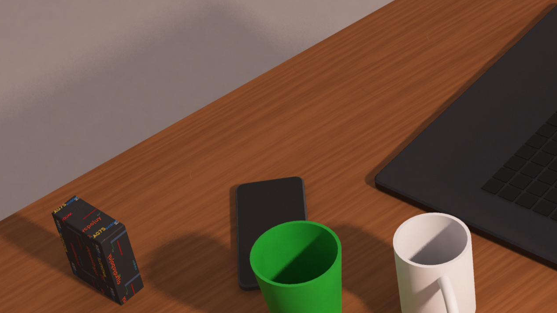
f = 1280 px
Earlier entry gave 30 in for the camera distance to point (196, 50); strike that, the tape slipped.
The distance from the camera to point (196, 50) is 102 in.
